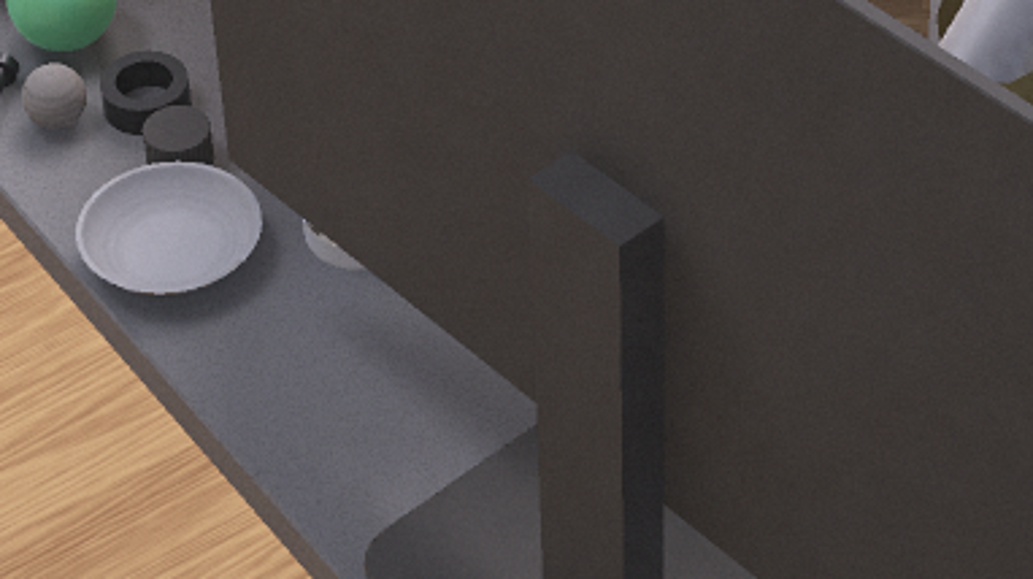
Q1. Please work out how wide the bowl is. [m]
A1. 0.1

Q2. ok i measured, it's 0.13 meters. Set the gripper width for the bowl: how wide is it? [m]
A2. 0.13

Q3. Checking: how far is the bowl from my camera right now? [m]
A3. 2.4

